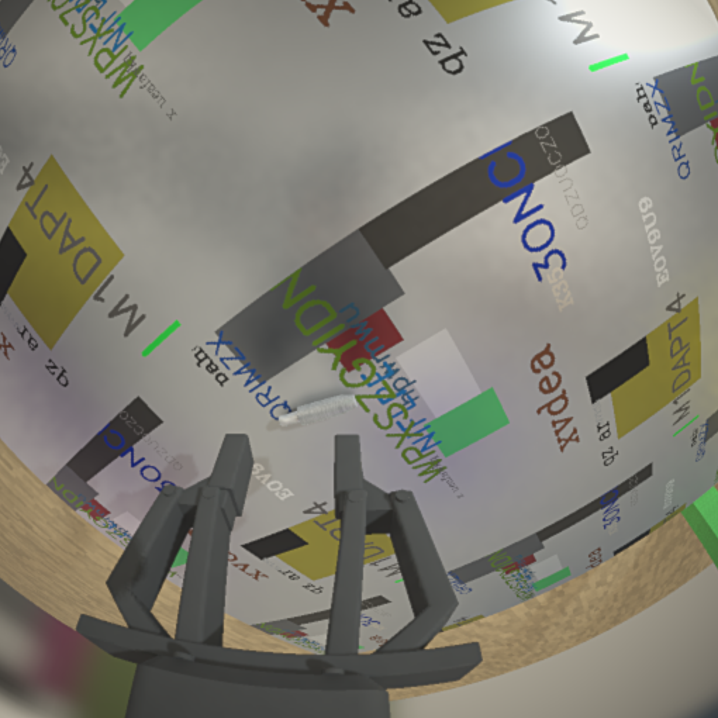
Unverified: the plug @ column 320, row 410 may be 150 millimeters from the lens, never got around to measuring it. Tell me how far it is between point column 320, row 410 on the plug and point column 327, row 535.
That's roughly 112 millimeters.
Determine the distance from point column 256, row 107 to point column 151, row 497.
Looks like 236 millimeters.
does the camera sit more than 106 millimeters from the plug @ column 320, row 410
Yes.
